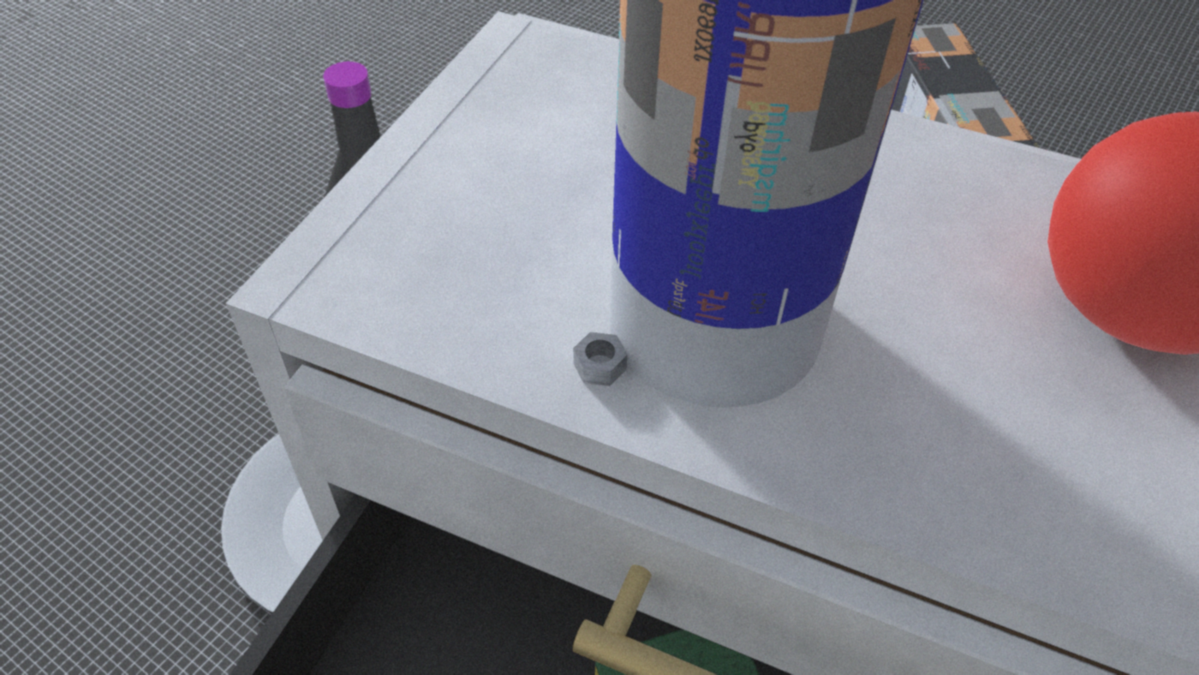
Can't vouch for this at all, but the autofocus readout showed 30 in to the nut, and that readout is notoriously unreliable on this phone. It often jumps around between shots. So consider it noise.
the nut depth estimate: 13.3 in.
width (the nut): 0.7 in.
